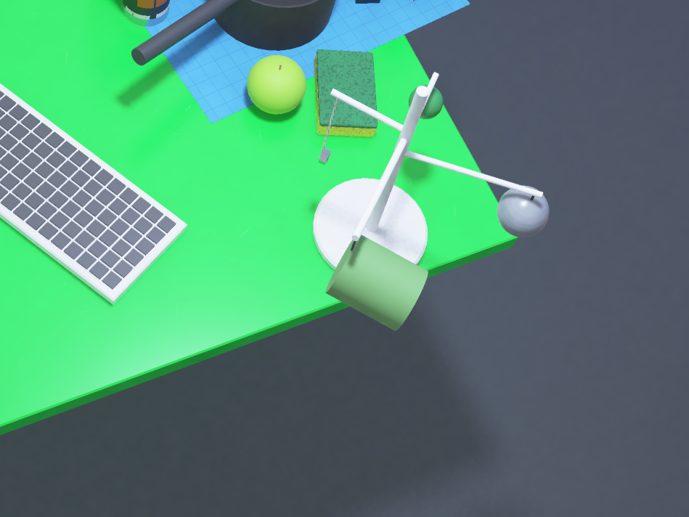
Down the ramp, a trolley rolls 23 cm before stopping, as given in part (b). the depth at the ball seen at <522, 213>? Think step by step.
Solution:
True span ≈ 5.4 cm
Edges: (497, 209), (547, 219)
Apparent span = √((547 - 497)² + (219 - 209)²) = 51 px
Focal length ≈ 1390 px
Depth = focal length × true span / apparent span = 1390 × 5.4 / 51 = 147.2 cm
